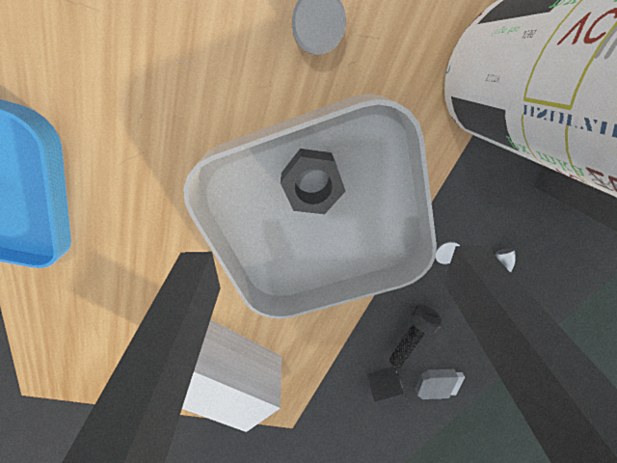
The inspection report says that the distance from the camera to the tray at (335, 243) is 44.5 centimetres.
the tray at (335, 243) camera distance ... 44.5 centimetres
